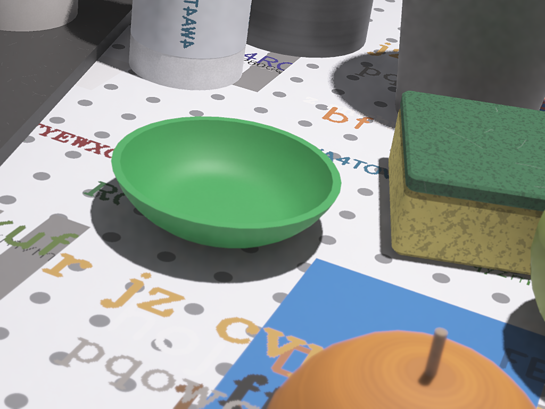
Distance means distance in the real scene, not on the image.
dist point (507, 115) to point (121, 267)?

Approximately 162 millimetres.

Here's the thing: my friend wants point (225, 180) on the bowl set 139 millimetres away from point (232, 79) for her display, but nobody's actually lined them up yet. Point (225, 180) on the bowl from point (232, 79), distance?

Approximately 97 millimetres.

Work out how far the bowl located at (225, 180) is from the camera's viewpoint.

Approximately 381 millimetres.

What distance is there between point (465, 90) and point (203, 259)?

Approximately 149 millimetres.

